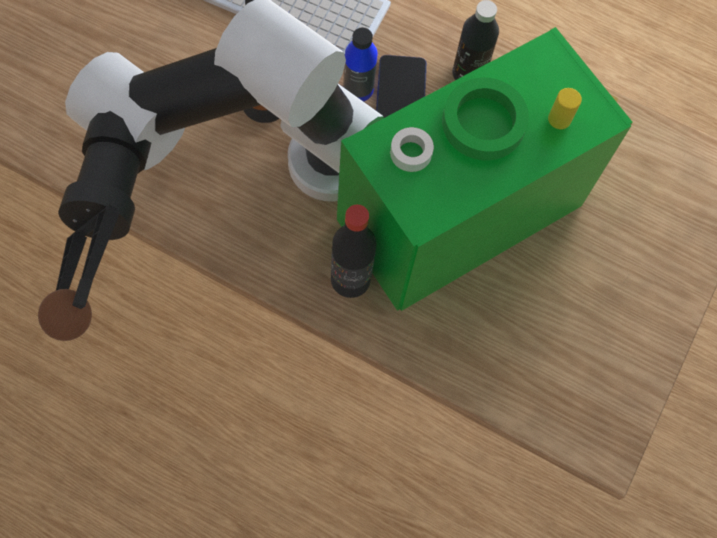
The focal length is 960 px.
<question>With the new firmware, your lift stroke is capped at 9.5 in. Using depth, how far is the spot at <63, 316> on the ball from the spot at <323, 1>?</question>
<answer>Approximately 31.5 in</answer>
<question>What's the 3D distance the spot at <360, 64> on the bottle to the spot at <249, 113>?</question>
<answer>Approximately 7.8 in</answer>
